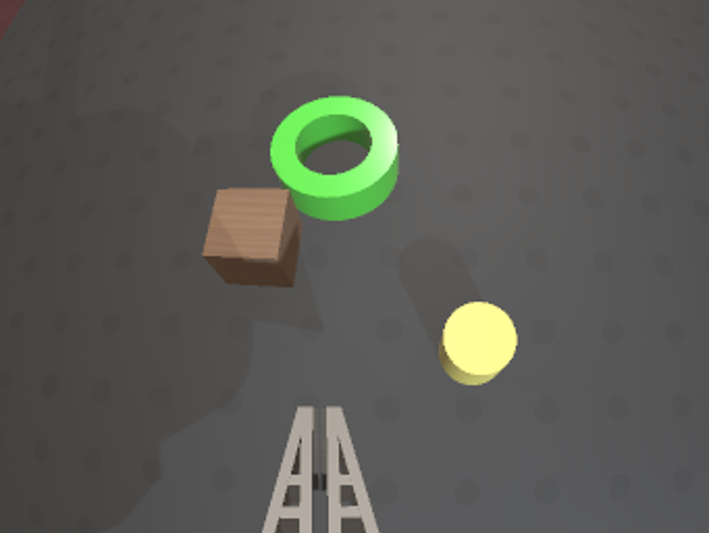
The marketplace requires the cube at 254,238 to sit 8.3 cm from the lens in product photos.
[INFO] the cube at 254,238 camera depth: 17.4 cm
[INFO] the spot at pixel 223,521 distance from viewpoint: 16.2 cm
